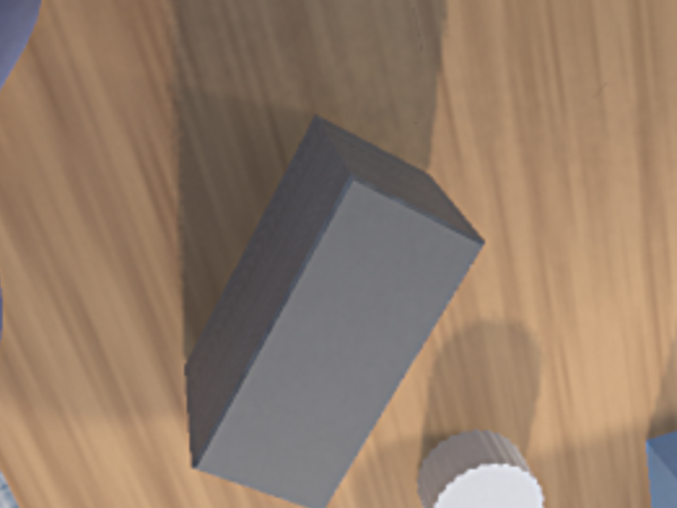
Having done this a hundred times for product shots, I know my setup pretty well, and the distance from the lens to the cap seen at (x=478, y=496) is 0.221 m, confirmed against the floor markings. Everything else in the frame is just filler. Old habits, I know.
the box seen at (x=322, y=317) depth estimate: 0.171 m.
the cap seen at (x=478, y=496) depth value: 0.221 m.
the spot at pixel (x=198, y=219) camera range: 0.205 m.
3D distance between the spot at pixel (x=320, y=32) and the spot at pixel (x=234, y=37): 0.016 m.
